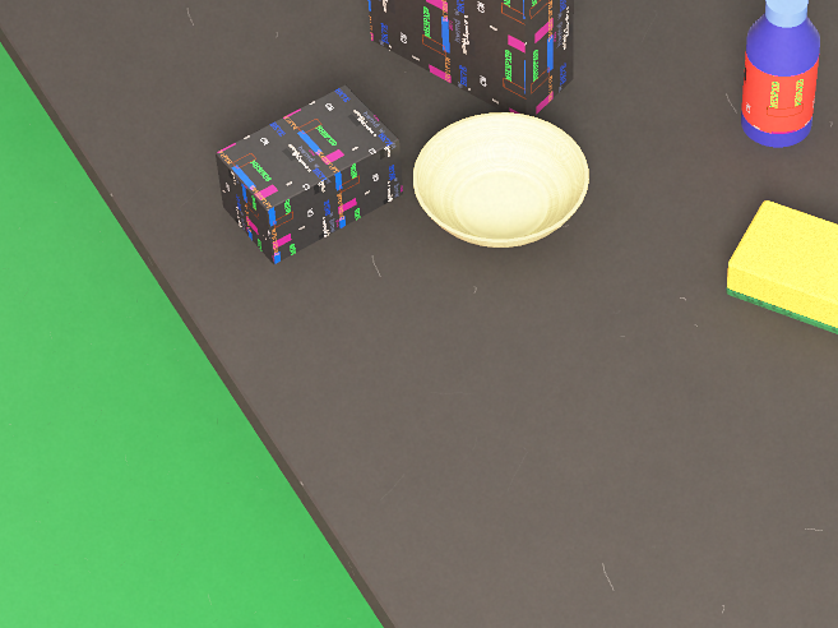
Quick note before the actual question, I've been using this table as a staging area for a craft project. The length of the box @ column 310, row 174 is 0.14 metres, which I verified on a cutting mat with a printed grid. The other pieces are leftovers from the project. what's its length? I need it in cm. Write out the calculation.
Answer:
True span: about 14.0 cm (as stated)
Answer: 14.0 cm
